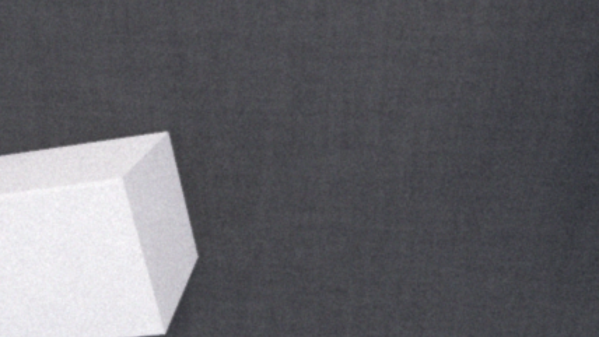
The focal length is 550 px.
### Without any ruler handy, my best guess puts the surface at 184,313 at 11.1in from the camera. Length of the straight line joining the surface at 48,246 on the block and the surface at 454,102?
4.4in.

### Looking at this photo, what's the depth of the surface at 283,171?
6.4in.

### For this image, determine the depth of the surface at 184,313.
7in.

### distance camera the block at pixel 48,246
4.9in.

